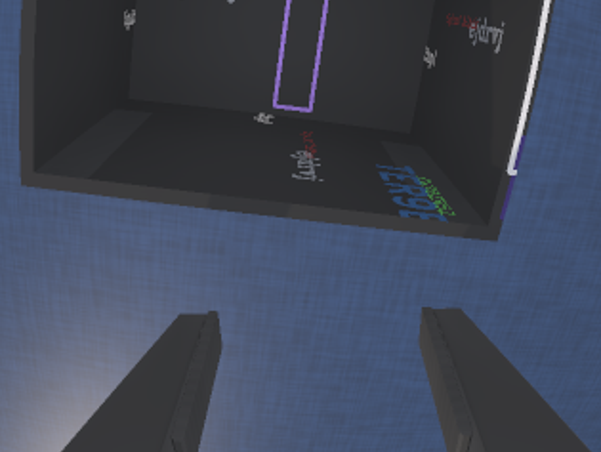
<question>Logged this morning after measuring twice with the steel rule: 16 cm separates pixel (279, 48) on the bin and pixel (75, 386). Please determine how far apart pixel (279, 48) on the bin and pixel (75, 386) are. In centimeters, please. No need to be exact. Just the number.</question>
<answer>16</answer>
